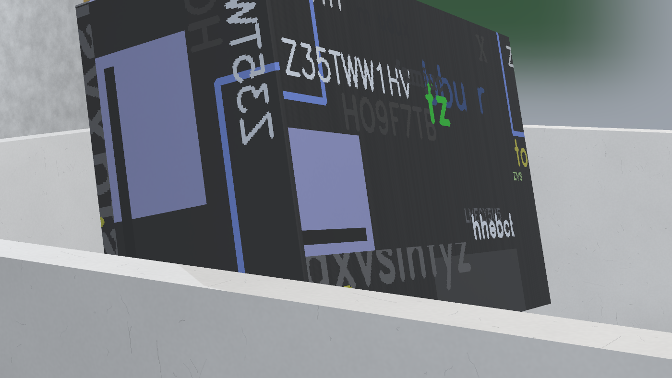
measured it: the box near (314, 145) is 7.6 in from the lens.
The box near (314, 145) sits 7.6 in from the camera.
